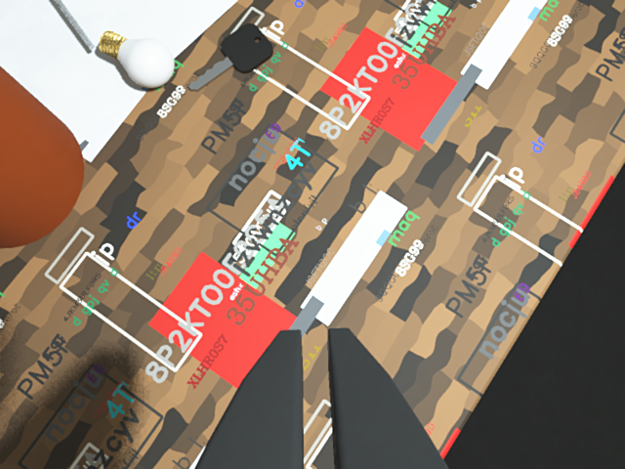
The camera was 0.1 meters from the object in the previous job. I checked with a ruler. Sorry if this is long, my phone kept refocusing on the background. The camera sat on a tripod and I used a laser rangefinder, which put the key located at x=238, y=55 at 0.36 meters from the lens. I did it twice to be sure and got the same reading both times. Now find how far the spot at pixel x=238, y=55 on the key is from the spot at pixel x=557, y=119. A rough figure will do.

~0.19 meters.

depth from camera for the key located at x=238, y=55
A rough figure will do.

0.36 meters.

